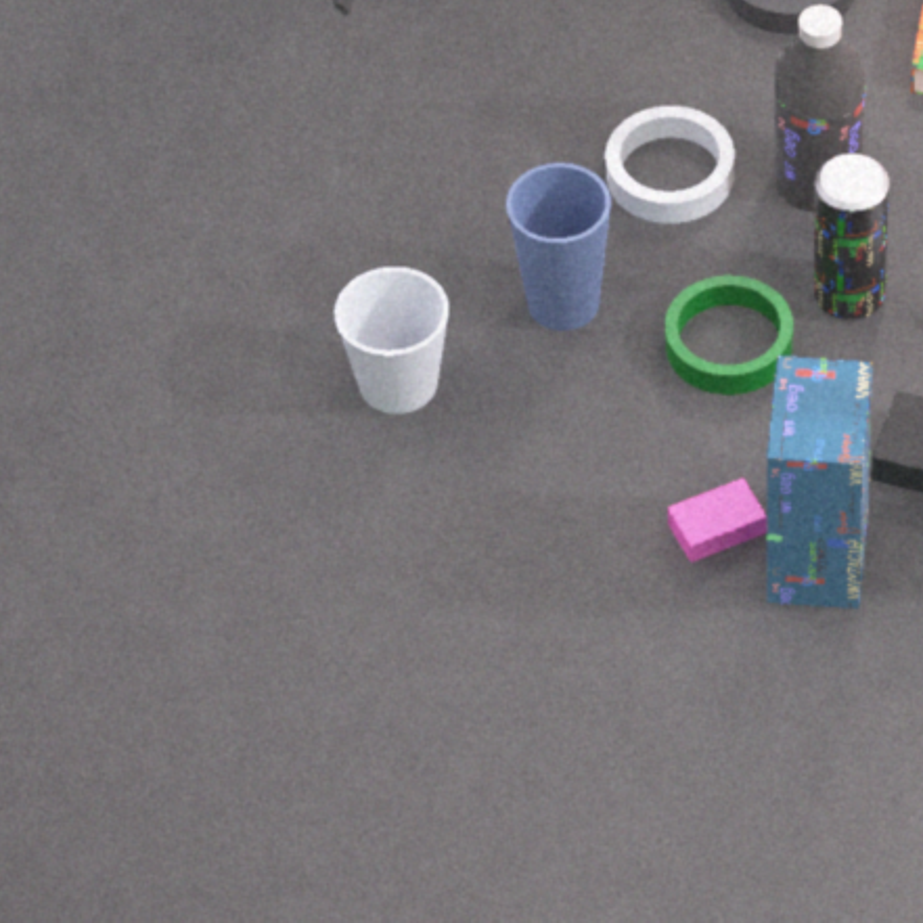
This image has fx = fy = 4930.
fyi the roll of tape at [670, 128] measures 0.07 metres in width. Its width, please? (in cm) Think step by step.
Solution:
Physical size = 7.0 cm (your figure)
Answer: 7.0 cm
